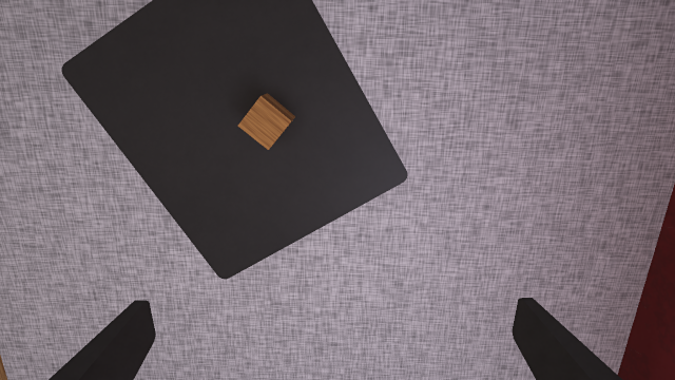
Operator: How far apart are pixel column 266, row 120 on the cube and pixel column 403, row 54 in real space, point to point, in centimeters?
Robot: approx. 15.3 centimeters
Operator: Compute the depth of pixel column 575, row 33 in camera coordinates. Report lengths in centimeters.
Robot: approx. 38.2 centimeters
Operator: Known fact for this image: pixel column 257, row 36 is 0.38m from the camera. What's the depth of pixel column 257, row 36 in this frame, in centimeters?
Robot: 38 centimeters
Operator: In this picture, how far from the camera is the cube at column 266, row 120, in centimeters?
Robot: approx. 36.8 centimeters
